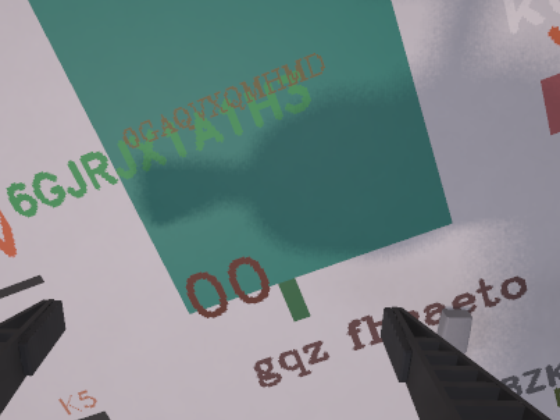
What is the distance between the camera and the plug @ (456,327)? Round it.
18 cm
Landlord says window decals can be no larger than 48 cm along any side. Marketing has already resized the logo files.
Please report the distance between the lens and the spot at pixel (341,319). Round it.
19 cm
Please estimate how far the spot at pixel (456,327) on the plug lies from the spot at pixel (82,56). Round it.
18 cm
